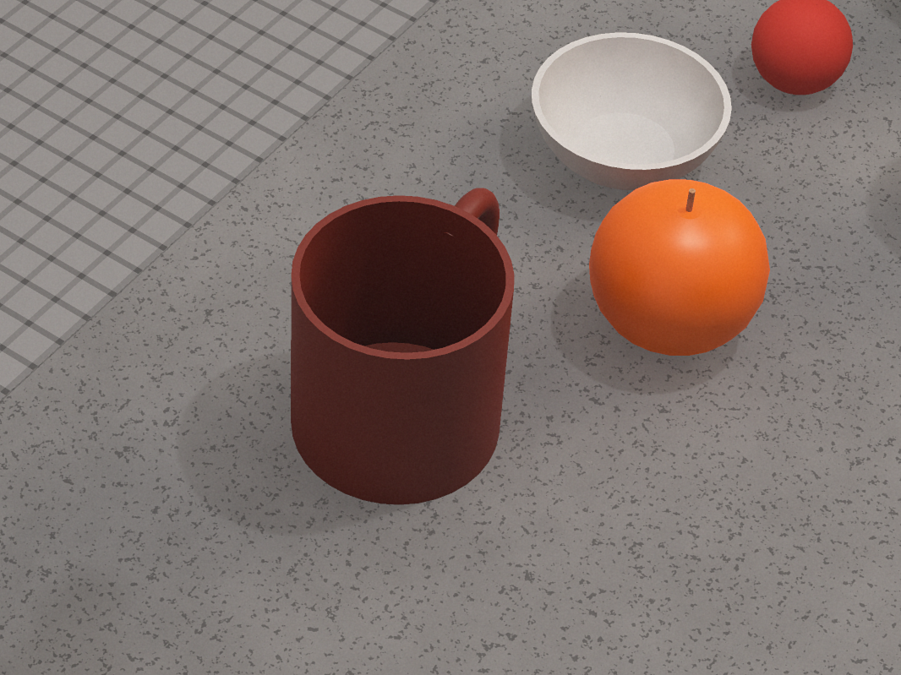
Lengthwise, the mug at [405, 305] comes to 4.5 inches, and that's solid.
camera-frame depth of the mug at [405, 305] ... 37.5 inches
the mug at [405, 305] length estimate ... 4.5 inches
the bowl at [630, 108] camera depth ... 41.7 inches
